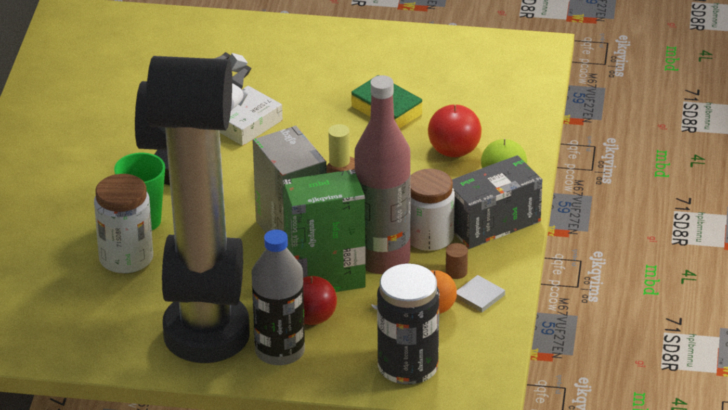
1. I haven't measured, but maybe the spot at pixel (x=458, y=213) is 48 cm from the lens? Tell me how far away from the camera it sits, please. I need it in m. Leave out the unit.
3.92
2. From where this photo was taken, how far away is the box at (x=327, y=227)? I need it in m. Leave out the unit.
3.78
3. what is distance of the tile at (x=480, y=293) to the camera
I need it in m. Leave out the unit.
3.84
